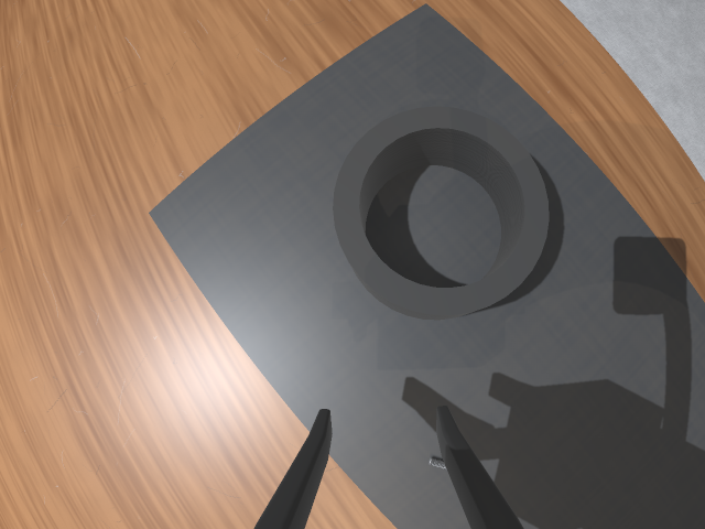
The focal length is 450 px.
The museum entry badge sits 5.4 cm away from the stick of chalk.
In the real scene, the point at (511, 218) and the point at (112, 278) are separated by 23.8 cm, point to point.
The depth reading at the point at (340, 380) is 23.8 cm.
